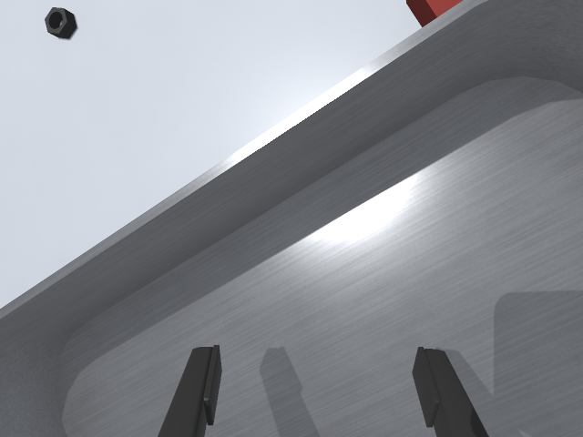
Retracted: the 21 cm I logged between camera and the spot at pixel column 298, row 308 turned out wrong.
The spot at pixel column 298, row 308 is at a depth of 19 cm.
